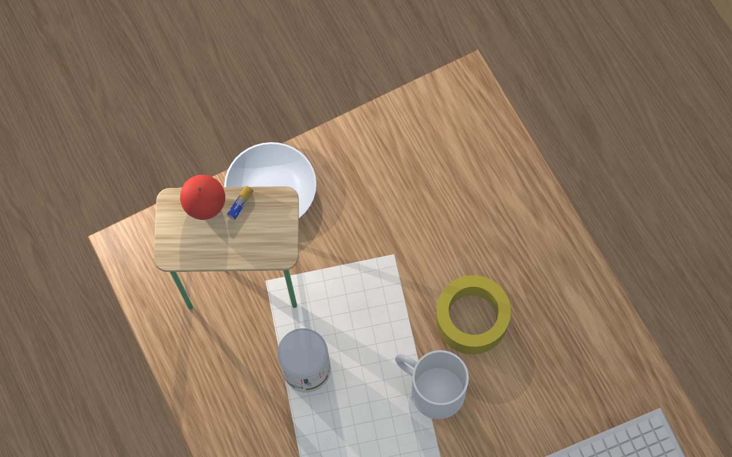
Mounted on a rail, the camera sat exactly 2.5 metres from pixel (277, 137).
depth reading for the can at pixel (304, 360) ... 1.5 metres
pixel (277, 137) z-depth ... 2.5 metres
